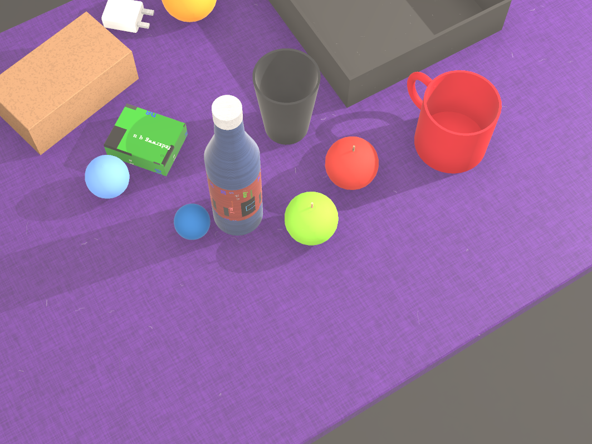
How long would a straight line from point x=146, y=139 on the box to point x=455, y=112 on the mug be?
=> approx. 39 cm
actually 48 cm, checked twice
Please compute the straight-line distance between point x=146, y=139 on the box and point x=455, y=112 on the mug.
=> 48 cm
